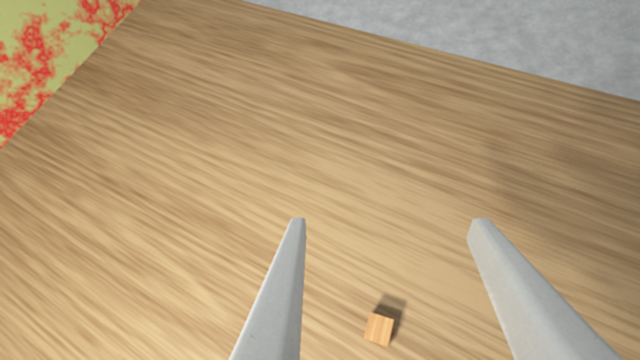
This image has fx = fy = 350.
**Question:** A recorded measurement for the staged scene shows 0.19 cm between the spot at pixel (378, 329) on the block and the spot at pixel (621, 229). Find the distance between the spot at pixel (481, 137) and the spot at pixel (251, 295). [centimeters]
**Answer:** 32.6 cm

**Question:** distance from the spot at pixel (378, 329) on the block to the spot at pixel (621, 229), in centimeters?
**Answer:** 0.19 cm can't be right. It looks like about 26.5 cm.

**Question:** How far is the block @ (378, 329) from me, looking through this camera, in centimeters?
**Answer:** 32.5 cm

